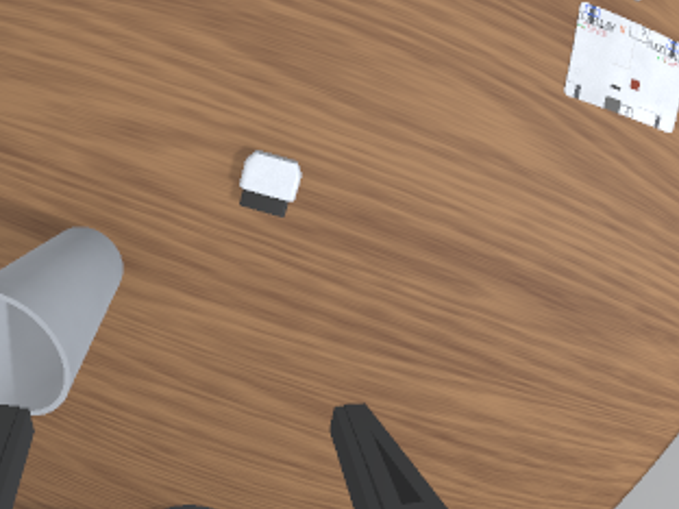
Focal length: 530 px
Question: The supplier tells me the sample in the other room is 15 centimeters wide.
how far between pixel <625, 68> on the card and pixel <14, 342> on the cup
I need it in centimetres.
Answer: 38 centimeters

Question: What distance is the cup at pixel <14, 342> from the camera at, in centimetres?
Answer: 24 centimeters

